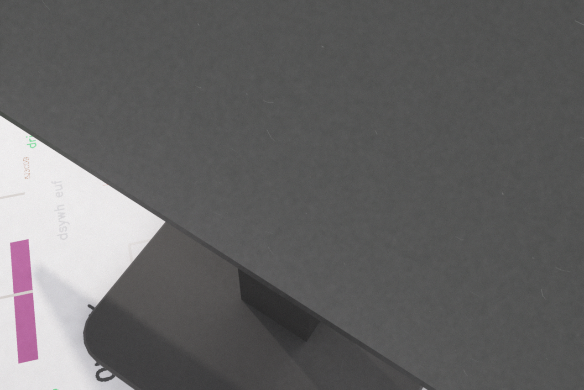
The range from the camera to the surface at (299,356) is 50.2 cm.
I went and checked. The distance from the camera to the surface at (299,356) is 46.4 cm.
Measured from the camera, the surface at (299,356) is 46.4 cm away.
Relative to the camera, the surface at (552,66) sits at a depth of 15.3 cm.
